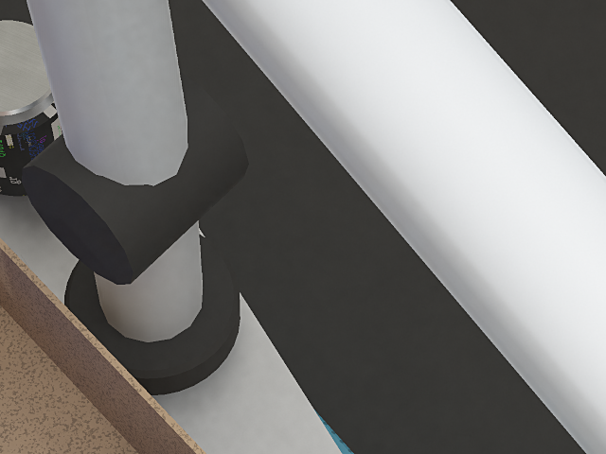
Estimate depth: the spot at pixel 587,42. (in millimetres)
1970mm
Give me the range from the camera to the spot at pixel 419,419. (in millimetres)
1702mm
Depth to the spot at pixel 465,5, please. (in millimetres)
1996mm
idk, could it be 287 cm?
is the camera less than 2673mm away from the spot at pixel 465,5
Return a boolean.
True
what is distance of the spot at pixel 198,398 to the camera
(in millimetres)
1040mm
